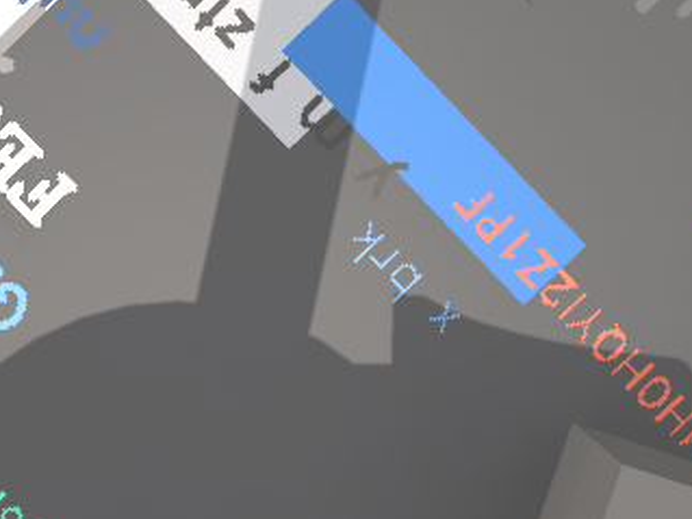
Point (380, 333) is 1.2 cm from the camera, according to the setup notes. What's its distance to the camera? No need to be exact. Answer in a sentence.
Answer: 1.2 cm can't be right. It looks like about 23 cm.
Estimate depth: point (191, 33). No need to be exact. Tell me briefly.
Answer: Somewhere near 23 cm.
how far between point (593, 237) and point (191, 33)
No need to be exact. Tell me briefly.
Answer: About 7 cm.
